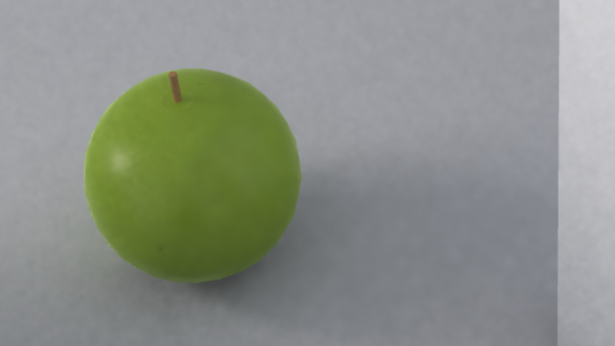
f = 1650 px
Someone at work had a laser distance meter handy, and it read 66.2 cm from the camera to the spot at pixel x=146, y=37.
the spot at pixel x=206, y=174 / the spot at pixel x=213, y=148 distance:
0.9 cm
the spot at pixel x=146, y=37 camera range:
66.2 cm
